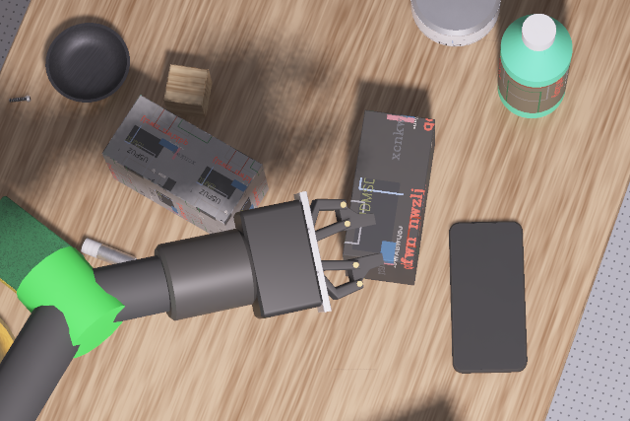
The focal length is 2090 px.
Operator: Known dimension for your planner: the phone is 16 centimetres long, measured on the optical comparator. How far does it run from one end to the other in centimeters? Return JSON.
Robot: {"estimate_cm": 16}
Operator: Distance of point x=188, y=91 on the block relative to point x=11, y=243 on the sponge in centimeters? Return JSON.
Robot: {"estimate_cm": 24}
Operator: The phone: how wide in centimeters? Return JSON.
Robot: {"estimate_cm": 8}
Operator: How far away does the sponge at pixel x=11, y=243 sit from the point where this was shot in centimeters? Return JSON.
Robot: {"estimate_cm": 215}
